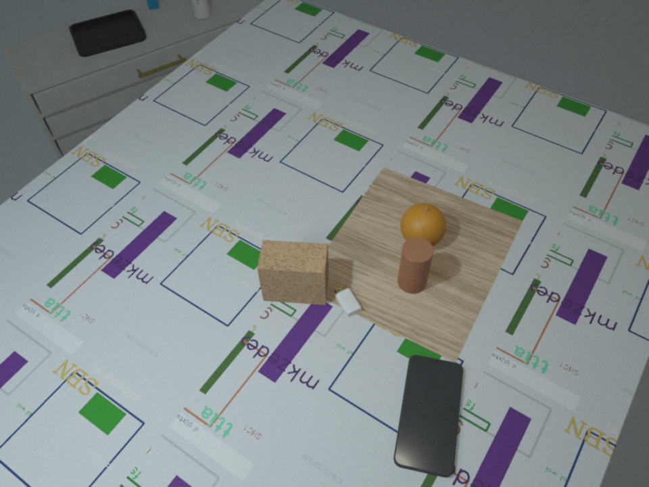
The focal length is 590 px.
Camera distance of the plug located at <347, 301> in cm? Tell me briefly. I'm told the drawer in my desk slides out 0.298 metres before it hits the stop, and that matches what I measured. About 87.9cm from the camera.
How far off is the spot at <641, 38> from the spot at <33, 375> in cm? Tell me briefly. Just about 270.4cm.
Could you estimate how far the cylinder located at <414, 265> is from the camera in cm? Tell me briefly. About 84cm.
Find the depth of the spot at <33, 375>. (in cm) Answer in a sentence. That's 83cm.
